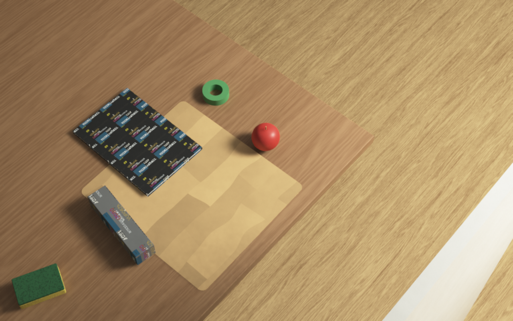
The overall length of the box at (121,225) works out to 0.6 ft.
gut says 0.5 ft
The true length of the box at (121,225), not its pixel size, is 0.6 ft.
